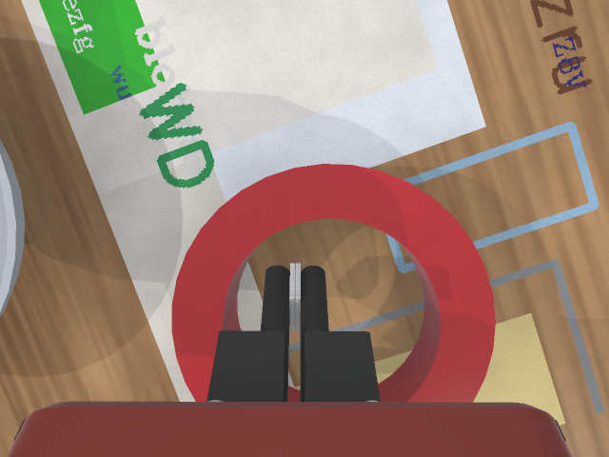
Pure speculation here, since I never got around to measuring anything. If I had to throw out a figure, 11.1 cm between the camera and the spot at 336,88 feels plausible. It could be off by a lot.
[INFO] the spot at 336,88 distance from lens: 15.9 cm
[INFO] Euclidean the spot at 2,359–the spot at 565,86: 25.4 cm
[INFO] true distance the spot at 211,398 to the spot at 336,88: 11.7 cm
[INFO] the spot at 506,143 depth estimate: 15.8 cm
